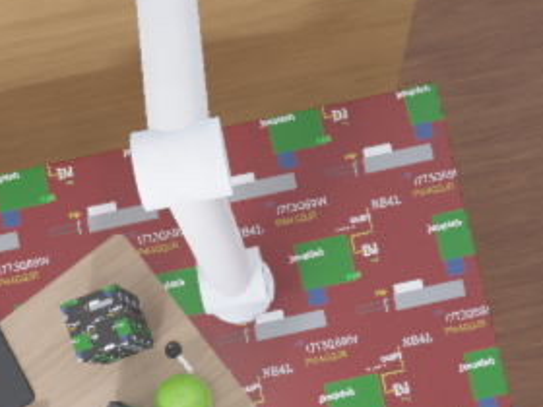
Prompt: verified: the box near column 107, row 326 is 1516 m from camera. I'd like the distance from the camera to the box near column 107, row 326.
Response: Roughly 1516 mm. The 1516 m figure must have the wrong number or unit.

